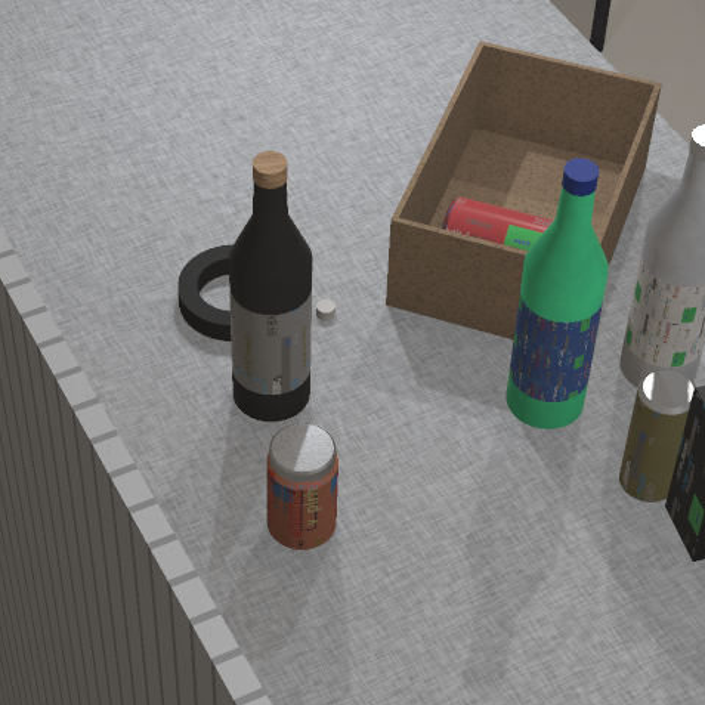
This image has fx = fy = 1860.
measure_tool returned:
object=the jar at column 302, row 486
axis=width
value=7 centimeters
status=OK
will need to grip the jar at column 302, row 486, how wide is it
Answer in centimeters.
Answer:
I'll go with the given 7 centimetres.
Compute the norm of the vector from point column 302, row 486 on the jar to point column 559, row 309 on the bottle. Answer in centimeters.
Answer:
32 centimetres
